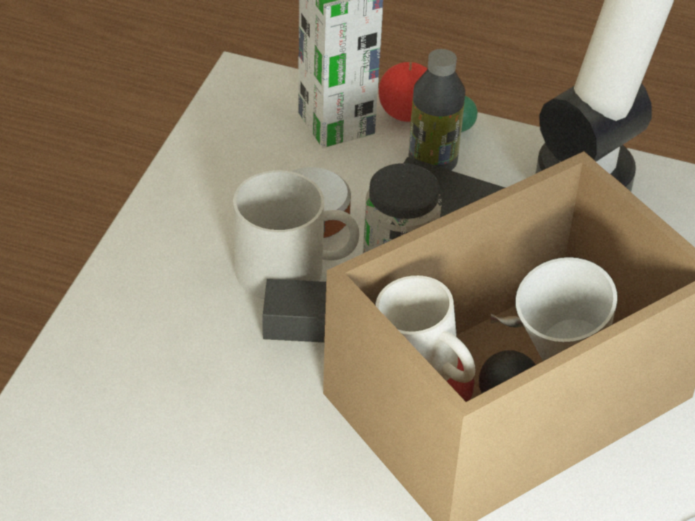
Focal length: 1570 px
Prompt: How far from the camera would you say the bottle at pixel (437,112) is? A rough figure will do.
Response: 1.7 m

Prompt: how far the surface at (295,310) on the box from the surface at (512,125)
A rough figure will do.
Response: 0.4 m

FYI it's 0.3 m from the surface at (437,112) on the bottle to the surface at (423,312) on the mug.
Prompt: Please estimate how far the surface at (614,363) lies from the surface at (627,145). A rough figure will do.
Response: 1.4 m

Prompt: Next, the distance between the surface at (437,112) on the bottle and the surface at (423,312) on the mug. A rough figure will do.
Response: 0.3 m

